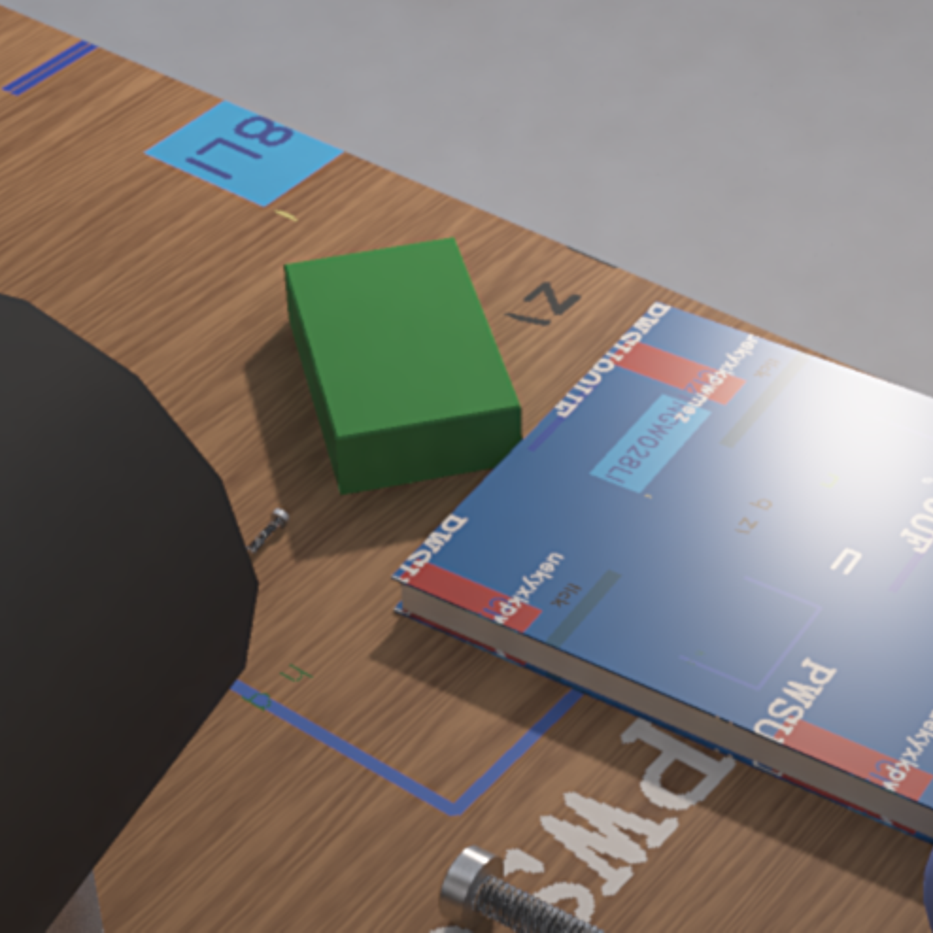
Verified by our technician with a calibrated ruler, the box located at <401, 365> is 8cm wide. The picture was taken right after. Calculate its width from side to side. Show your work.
True size ≈ 8.0 cm, as given
So the width is 8.0 cm.
